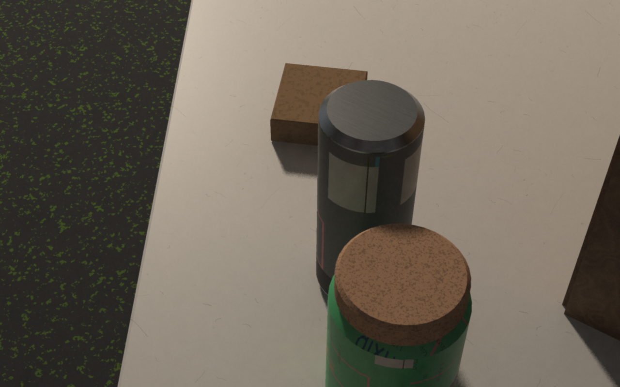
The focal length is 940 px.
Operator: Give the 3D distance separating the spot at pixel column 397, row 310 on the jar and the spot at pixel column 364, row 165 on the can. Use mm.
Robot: around 81 mm
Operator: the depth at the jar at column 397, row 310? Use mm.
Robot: around 407 mm
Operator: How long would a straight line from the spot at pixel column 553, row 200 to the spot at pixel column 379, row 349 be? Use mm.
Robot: around 237 mm
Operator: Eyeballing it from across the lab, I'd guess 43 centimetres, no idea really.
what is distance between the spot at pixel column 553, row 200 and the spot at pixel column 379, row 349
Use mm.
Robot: around 237 mm
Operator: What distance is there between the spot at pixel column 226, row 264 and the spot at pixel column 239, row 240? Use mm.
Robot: around 20 mm
